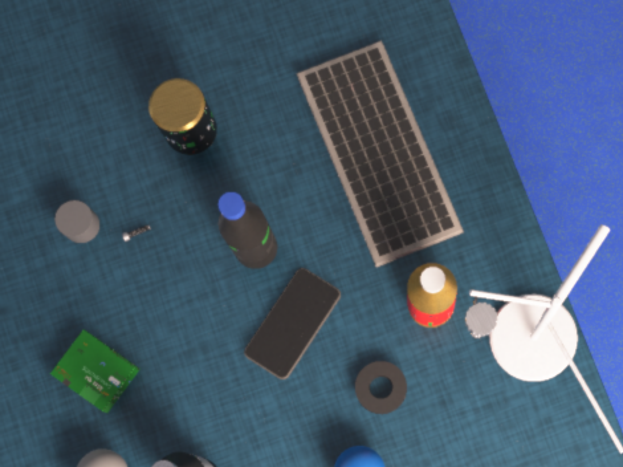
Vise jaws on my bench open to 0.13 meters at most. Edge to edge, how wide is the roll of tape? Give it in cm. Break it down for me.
Depth ≈ 160.1 cm
Edge pixels: (355, 387), (406, 387)
Size in the image = 406 − 355 = 51 px
Focal length ≈ 1190 px
Actual size = depth × size in the image ÷ focal length = 160.1 × 51 ÷ 1190 = 6.9 cm
